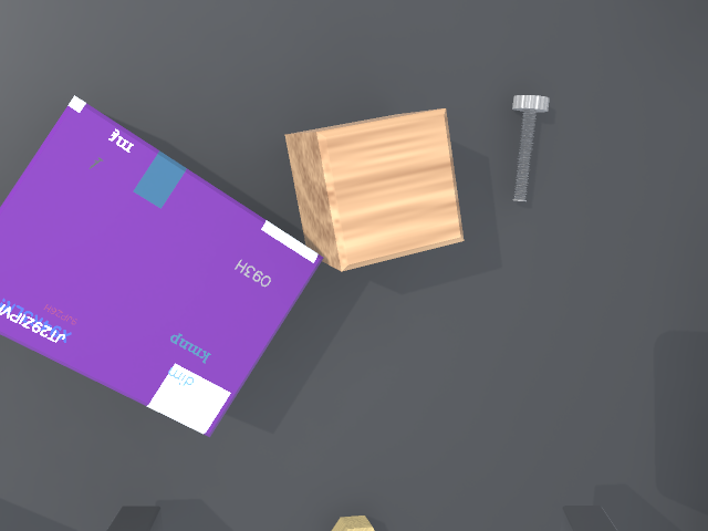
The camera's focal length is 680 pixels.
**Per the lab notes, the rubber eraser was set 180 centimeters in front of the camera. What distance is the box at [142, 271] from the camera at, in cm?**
14.3

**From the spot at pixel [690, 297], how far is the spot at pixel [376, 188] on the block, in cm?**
13.4

